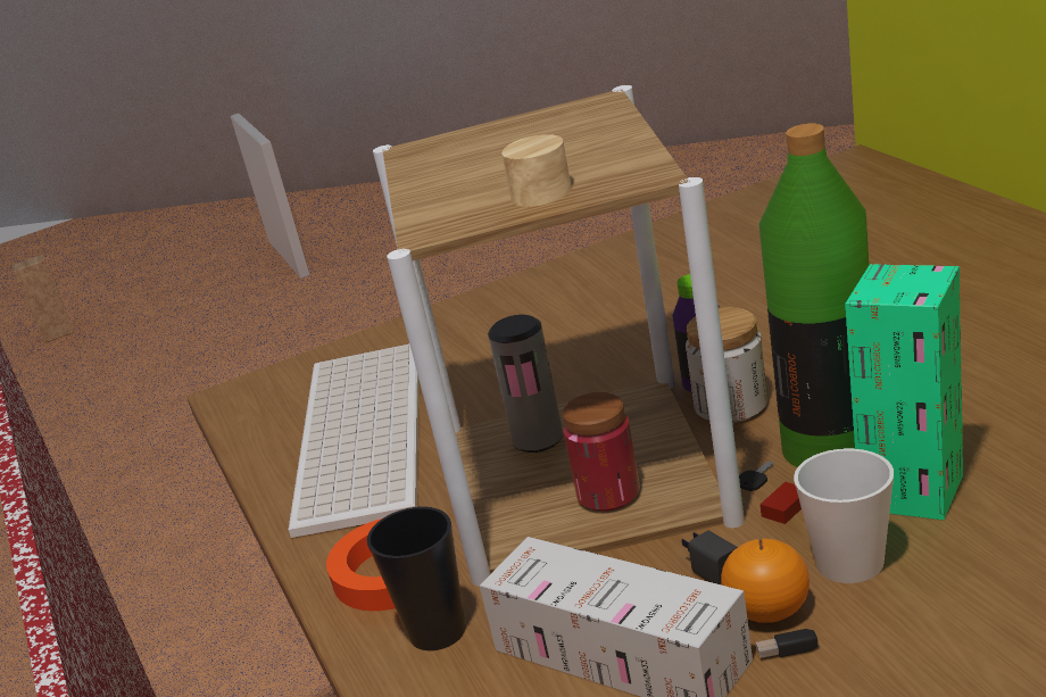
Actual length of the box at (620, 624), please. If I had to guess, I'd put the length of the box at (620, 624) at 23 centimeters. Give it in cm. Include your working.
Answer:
Depth ≈ 107.3 cm
Opposite edges: (481, 593), (750, 660)
Apparent size = √((750 − 481)² + (660 − 593)²) = 277 px
Focal length ≈ 1350 px
Real size = depth × apparent size / focal length = 107.3 × 277 / 1350 = 22.0 cm
